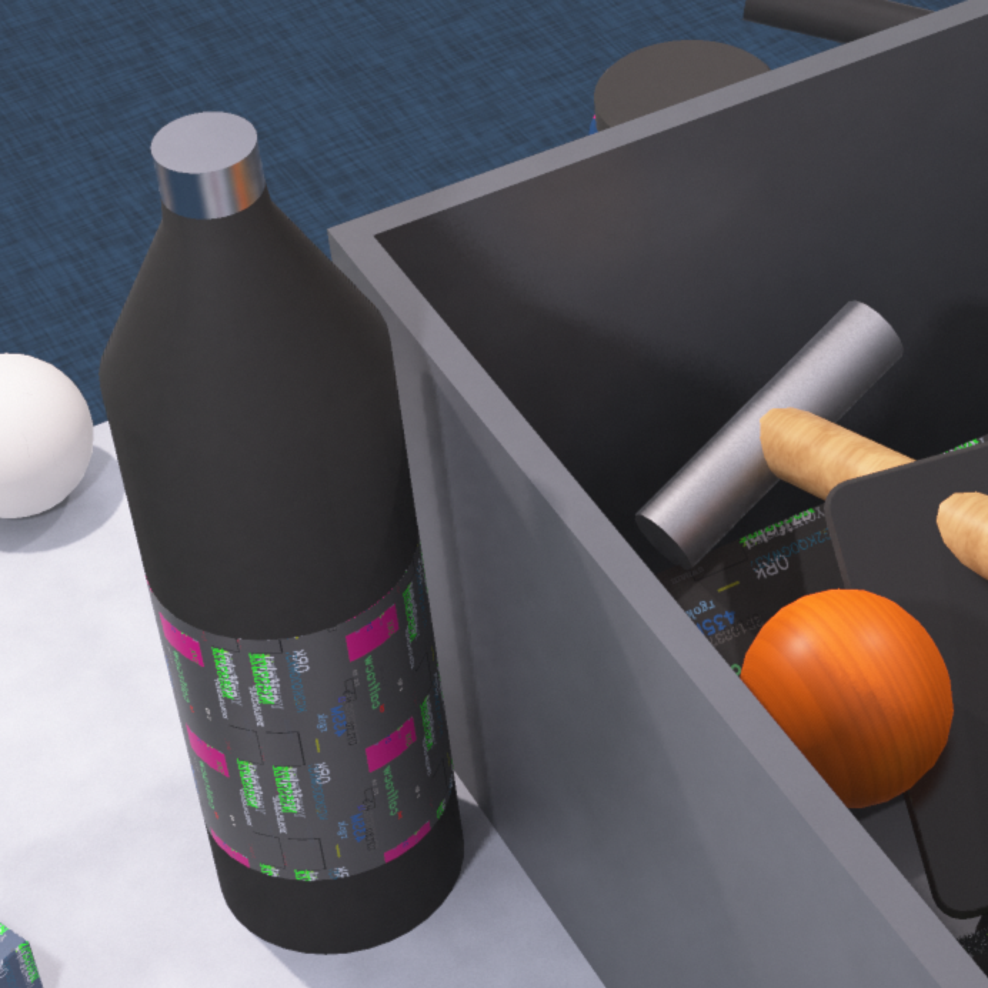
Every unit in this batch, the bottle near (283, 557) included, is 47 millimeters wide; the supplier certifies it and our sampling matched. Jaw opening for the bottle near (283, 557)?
47 millimeters
